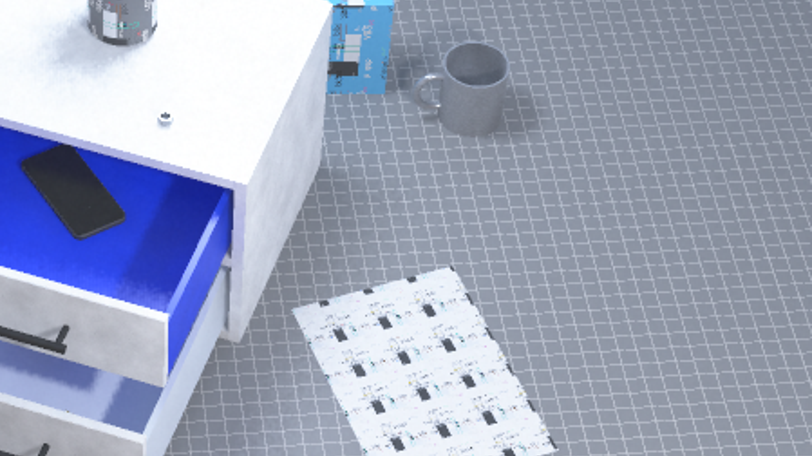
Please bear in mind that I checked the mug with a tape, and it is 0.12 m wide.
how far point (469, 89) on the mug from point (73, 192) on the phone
0.56 m
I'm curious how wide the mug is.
The answer is 0.12 m.
